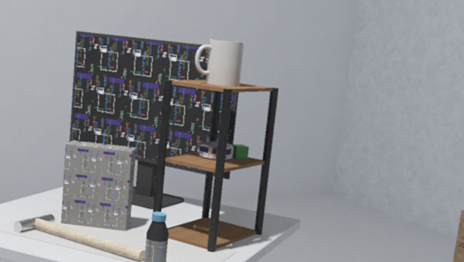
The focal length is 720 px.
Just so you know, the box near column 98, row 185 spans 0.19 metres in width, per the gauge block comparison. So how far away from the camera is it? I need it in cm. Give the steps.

Physical size ~ 19.0 cm, as given
Edge pixels: (64, 183), (133, 188)
Apparent size = sqrt((133 - 64)**2 + (188 - 183)**2) = 69 px
Depth = focal length * physical size / apparent size = 720 * 19.0 / 69 = 198.3 cm
